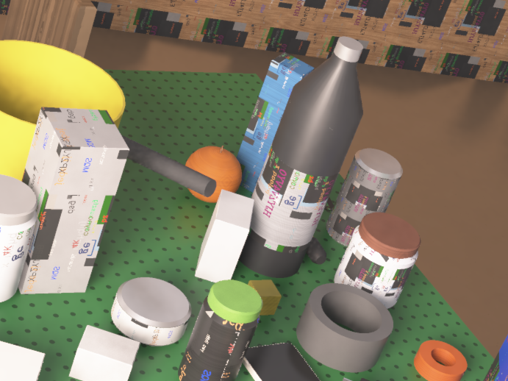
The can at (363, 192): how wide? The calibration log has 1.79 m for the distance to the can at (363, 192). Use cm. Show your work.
Distance from the camera = 179.0 cm (from the question)
Endpoints: (341, 189), (387, 208)
Size in pixels = sqrt((387 - 341)^2 + (208 - 189)^2) = 50 px
Focal length: about 1360 px
True size = distance from the camera * size in pixels / focal length = 179.0 * 50 / 1360 = 6.6 cm
